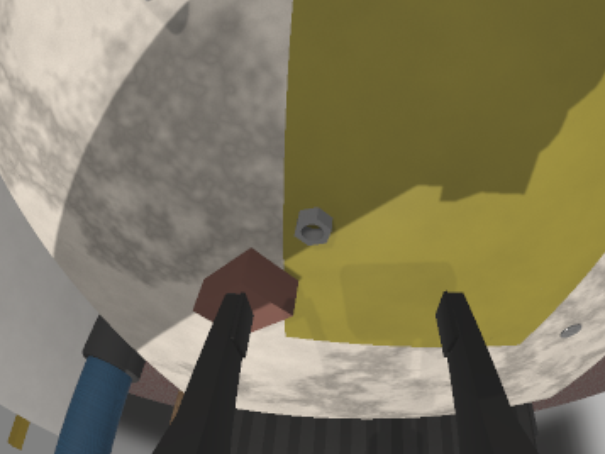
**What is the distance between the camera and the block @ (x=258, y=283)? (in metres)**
Approximately 0.171 m

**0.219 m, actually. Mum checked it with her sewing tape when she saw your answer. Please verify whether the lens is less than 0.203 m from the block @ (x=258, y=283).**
No

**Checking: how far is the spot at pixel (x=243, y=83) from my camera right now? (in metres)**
Approximately 0.149 m

